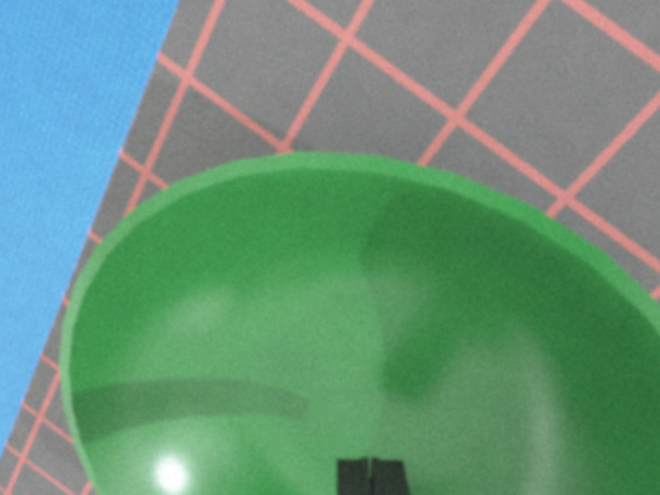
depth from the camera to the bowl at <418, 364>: 16 centimetres
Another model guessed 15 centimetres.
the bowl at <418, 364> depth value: 16 centimetres
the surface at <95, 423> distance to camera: 16 centimetres
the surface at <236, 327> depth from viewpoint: 17 centimetres
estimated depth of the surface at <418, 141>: 14 centimetres
